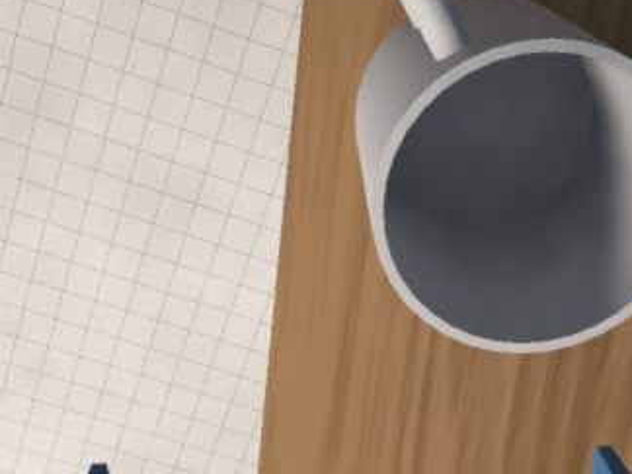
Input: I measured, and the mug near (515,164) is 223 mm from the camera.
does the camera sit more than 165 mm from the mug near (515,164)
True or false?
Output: True.
